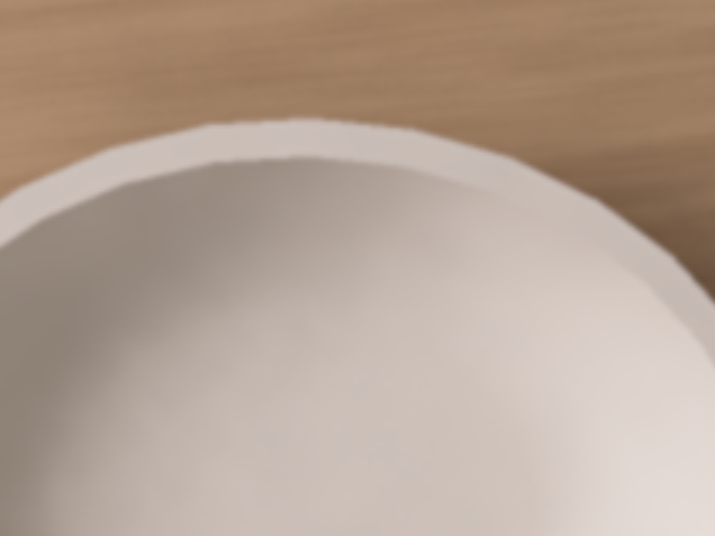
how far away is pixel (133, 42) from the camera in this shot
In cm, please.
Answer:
13.2 centimetres
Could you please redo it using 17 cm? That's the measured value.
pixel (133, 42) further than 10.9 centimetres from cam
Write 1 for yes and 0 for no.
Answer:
1
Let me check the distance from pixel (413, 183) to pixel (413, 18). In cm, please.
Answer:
2.3 centimetres
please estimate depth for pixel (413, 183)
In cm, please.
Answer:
15.8 centimetres
